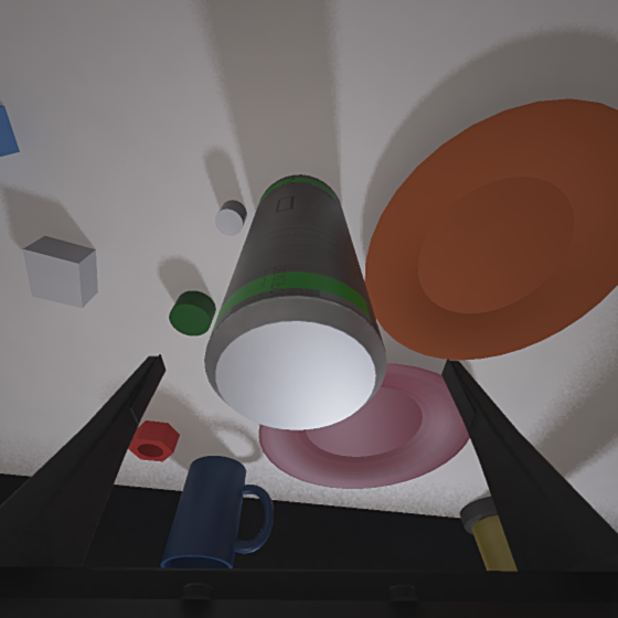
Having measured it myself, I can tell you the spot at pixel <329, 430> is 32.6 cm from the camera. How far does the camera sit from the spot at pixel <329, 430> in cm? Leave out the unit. 32.6
